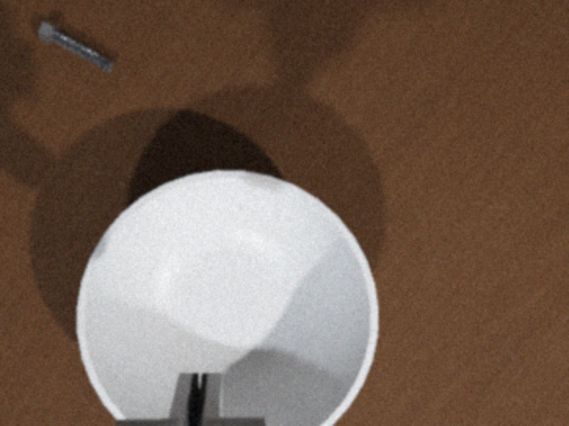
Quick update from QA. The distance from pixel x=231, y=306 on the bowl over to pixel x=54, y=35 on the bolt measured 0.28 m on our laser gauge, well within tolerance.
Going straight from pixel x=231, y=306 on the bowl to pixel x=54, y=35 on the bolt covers 0.28 m.
